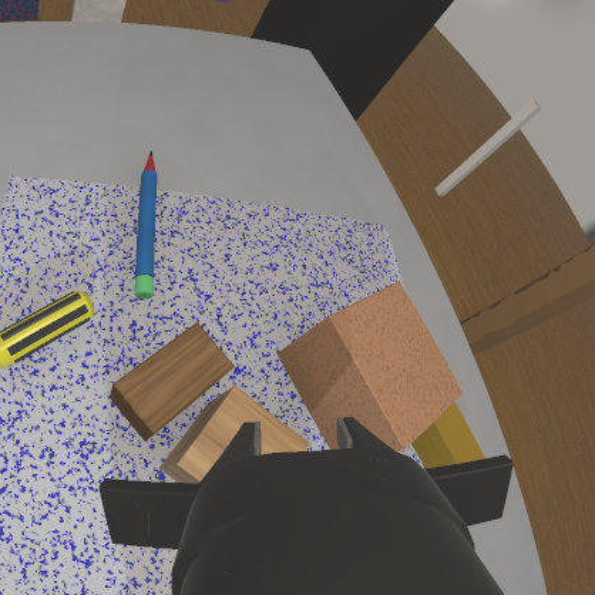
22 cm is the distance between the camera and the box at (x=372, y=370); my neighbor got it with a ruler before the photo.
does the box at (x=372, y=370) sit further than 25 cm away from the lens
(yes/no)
No.

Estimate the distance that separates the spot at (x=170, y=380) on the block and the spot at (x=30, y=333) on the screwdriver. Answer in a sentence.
Measured in 3D, the distance from the spot at (x=170, y=380) on the block to the spot at (x=30, y=333) on the screwdriver is 8 cm.

